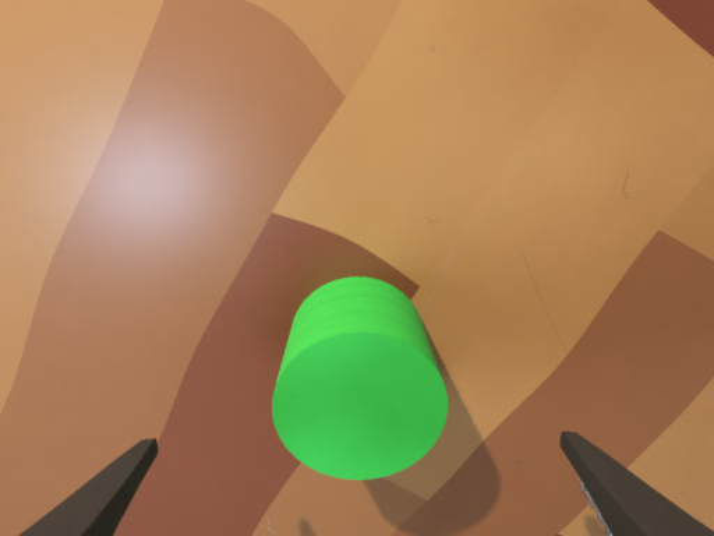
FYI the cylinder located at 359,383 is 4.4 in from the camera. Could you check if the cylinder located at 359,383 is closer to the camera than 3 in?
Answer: no
